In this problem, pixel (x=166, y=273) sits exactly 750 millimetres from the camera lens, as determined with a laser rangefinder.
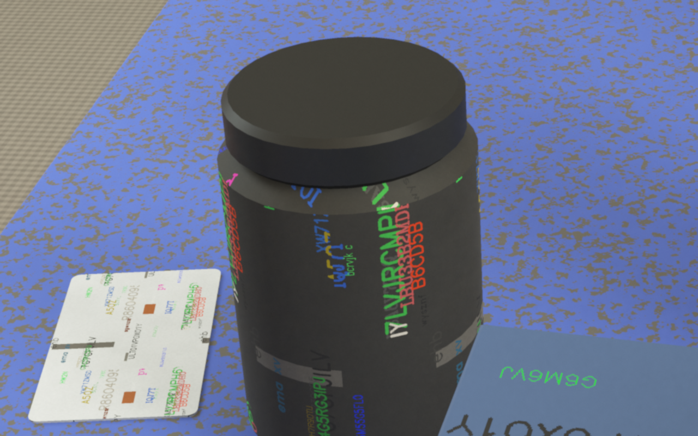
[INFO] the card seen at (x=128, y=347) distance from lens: 700 millimetres.
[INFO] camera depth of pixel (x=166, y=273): 750 millimetres.
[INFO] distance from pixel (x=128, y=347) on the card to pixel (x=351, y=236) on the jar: 182 millimetres.
